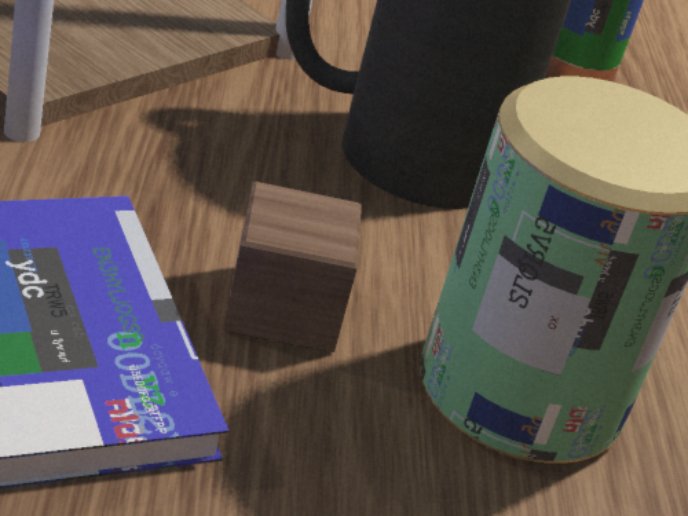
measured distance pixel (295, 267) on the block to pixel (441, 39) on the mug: 4.9 in
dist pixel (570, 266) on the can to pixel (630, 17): 11.4 in
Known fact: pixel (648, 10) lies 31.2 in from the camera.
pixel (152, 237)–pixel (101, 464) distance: 4.8 in
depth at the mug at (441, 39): 21 in
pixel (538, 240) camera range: 16.2 in
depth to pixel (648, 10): 31.2 in
